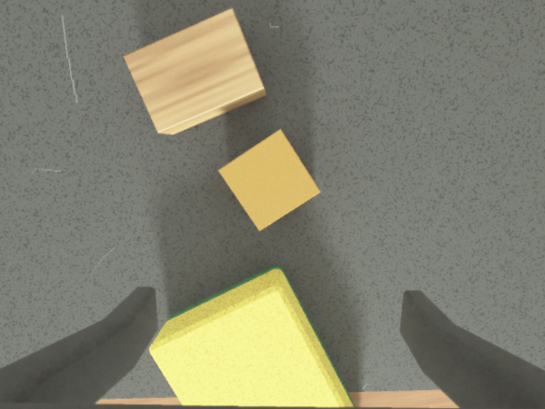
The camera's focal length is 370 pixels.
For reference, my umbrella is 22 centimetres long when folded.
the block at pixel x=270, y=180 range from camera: 16 centimetres.
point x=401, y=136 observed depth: 19 centimetres.
